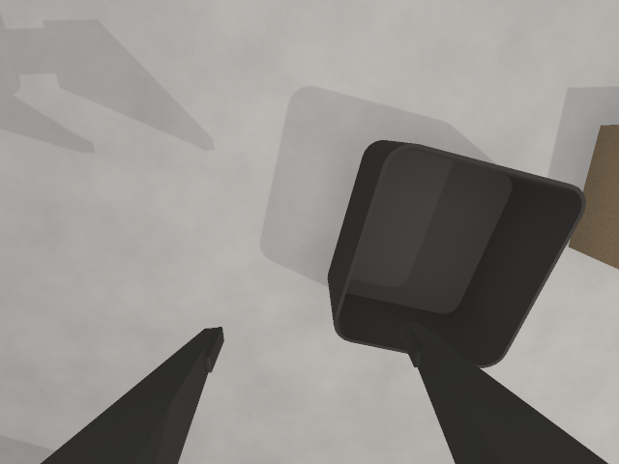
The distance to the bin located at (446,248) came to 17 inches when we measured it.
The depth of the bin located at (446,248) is 17 inches.
